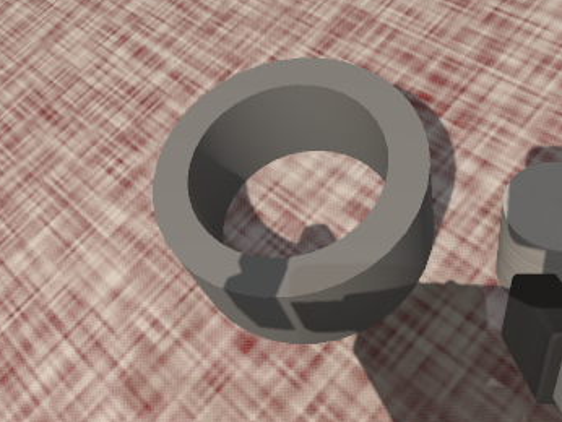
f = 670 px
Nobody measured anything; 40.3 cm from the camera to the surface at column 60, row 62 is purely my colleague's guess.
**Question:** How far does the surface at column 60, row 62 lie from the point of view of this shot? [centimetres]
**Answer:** 37.6 cm

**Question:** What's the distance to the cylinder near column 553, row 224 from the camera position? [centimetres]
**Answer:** 21.4 cm

